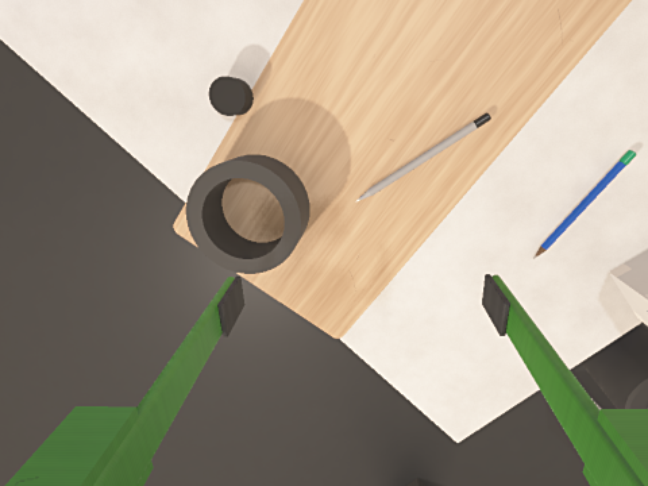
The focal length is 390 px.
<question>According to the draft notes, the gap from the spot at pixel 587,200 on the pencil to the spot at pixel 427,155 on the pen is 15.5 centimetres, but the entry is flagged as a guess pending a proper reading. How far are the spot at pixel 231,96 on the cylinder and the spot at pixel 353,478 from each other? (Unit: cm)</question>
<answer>175.6</answer>
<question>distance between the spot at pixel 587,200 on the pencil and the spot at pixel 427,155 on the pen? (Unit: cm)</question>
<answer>15.6</answer>
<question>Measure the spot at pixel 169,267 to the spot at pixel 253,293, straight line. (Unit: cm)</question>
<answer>31.5</answer>
